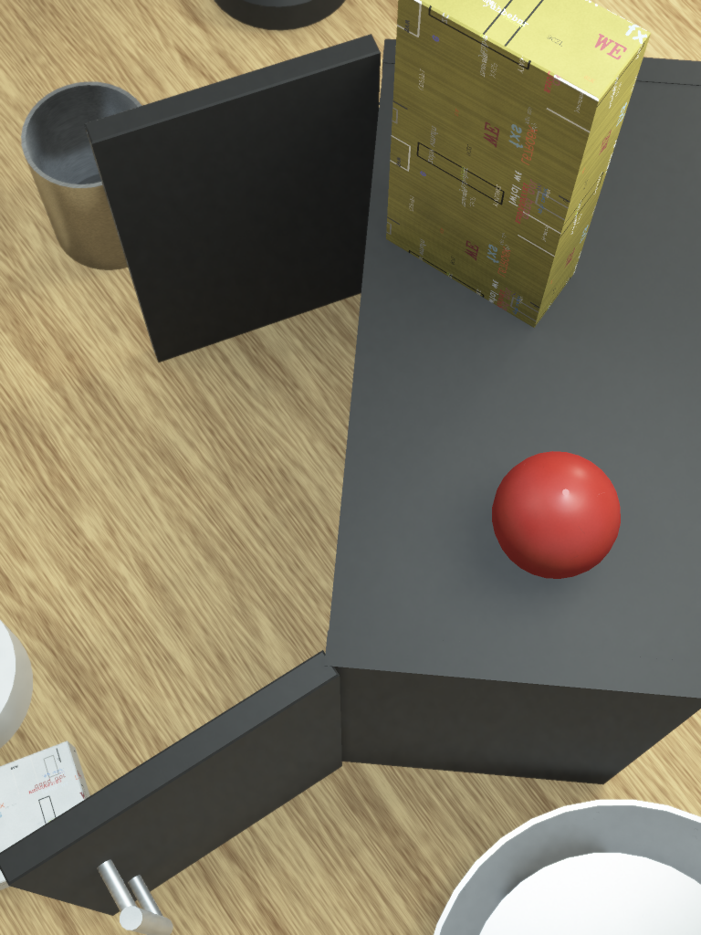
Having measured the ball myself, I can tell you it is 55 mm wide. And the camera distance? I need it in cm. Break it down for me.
Physical size ≈ 5.5 cm (given)
Edge pixels: (492, 514), (620, 514)
Apparent size = 620 − 492 = 128 px
Focal length ≈ 1280 px
Distance = focal length × physical size / apparent size = 1280 × 5.5 / 128 = 55.0 cm
